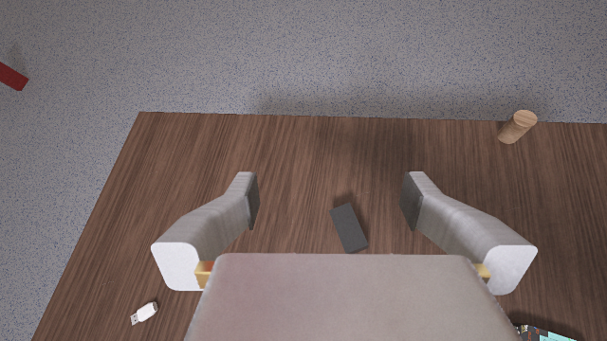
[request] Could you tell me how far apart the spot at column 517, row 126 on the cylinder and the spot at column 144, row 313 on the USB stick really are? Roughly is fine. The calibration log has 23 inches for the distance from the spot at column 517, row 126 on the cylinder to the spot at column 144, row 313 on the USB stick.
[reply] 23 inches
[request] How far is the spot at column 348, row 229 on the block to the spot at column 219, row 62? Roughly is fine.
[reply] 71 inches
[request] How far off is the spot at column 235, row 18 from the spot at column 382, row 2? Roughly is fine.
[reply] 42 inches
